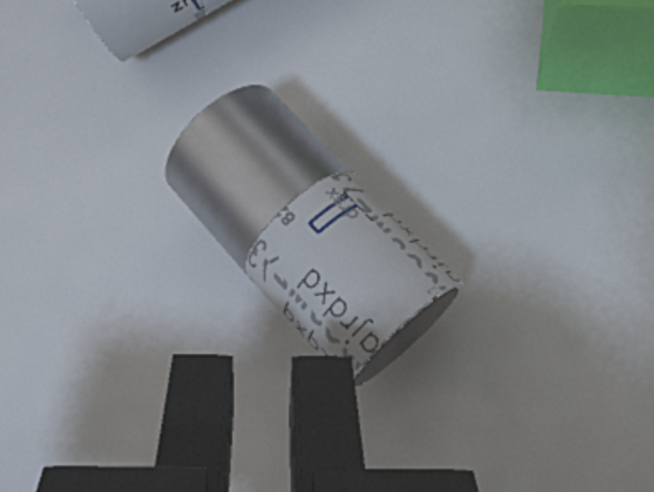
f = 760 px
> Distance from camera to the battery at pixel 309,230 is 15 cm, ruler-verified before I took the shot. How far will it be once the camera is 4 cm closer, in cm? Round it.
11 cm
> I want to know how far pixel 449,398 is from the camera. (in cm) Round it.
17 cm
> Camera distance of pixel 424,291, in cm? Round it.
15 cm
